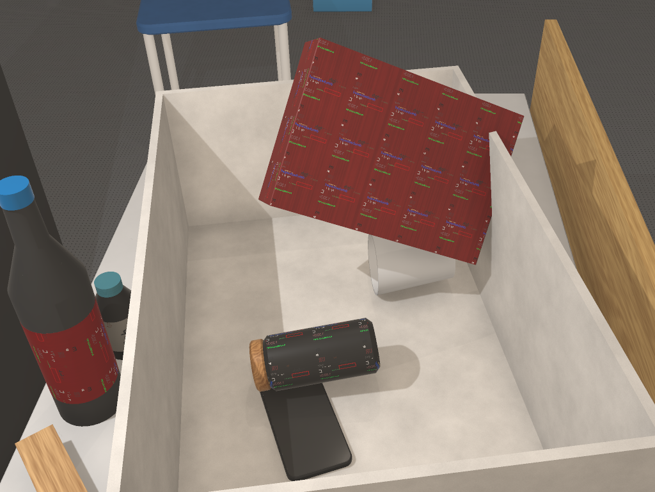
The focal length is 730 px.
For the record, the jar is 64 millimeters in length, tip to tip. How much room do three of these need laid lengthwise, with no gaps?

192 millimeters

